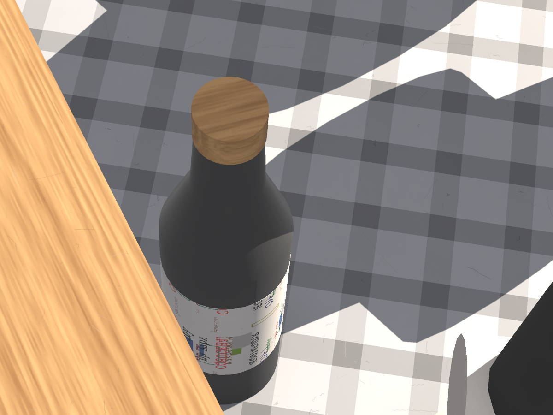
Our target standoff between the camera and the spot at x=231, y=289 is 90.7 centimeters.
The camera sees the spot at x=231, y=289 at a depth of 59.5 centimeters.
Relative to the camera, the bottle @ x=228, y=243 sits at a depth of 57.6 centimeters.
